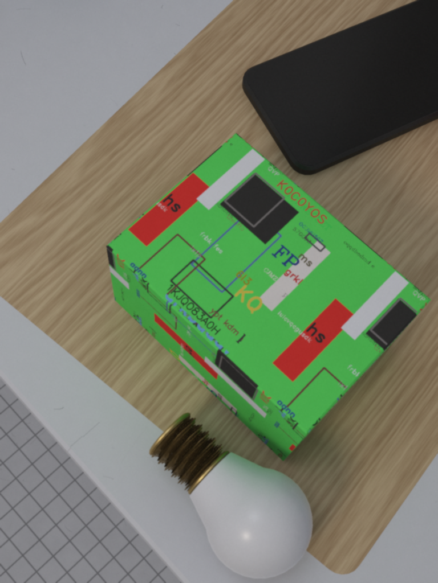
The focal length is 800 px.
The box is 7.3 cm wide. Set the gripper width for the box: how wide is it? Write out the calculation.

Actual span ≈ 7.3 cm (as stated)
There's nothing to calculate: the width is 7.3 cm.
